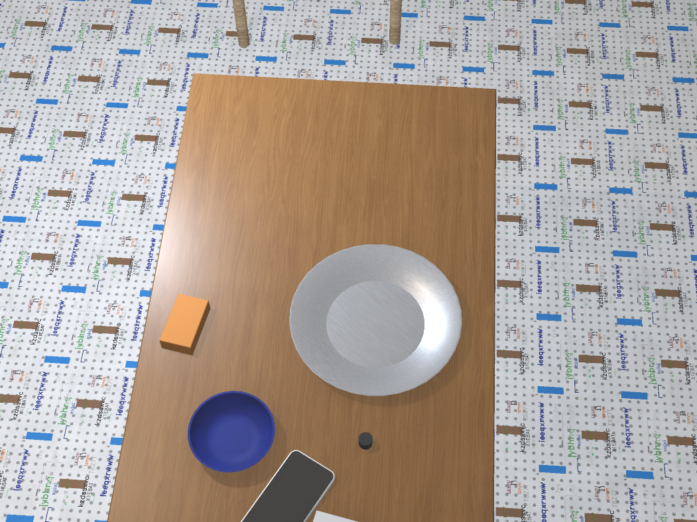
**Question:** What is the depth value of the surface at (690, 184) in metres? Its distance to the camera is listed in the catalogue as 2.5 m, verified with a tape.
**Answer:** 2.5 m

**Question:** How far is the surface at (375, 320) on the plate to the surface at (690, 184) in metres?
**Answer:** approx. 1.19 m

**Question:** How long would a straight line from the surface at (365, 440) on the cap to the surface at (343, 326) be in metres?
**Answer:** approx. 0.18 m

